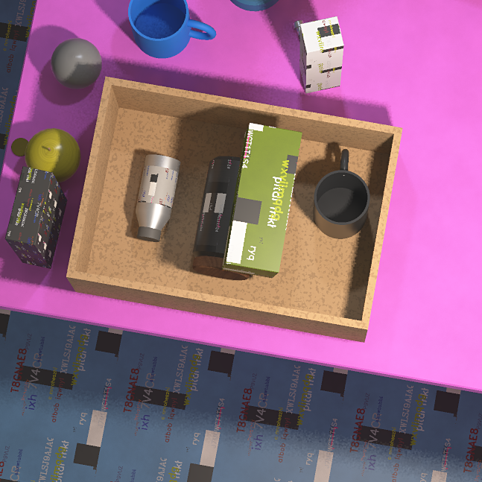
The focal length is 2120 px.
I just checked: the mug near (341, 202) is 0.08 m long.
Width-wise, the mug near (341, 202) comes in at 0.05 m.
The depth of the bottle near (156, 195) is 1.97 m.
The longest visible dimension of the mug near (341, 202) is 0.08 m.
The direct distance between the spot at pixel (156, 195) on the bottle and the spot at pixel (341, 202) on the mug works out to 0.18 m.
